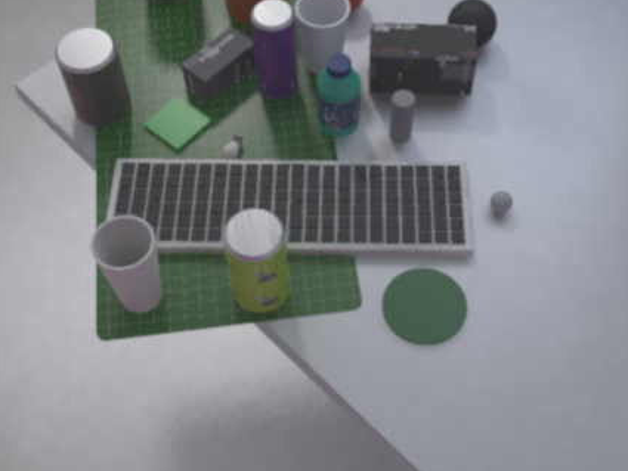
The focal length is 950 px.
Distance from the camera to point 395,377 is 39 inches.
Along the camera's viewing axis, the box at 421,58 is 45 inches out.
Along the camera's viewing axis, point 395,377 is 39 inches out.
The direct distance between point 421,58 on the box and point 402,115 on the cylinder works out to 3 inches.
